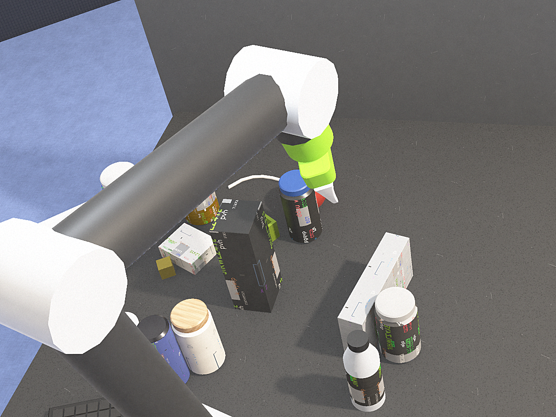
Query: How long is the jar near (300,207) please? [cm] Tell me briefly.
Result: My estimate is 13.8 centimeters.
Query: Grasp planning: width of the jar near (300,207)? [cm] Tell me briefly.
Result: Approximately 5.9 centimeters.
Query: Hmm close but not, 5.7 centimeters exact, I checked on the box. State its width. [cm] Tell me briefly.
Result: 5.7 centimeters wide.
